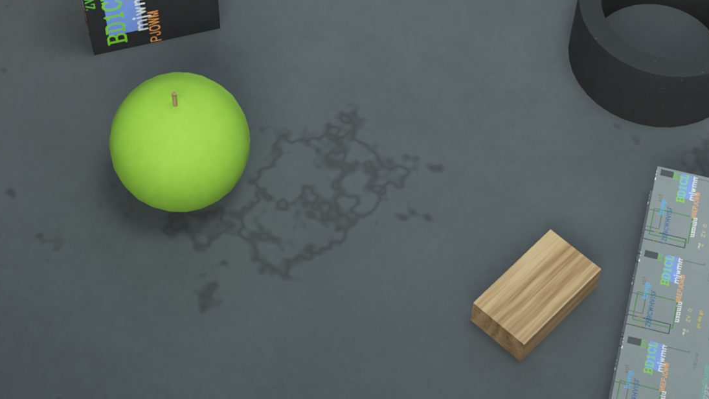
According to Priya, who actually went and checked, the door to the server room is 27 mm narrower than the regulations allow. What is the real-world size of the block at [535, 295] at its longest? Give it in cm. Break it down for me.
Distance from the camera ≈ 88.1 cm
Opposite edges: (491, 337), (578, 251)
Apparent size = √((578 - 491)² + (337 - 251)²) = 122 px
Focal length ≈ 1700 px
True size = distance from the camera × apparent size / focal length = 88.1 × 122 / 1700 = 6.3 cm
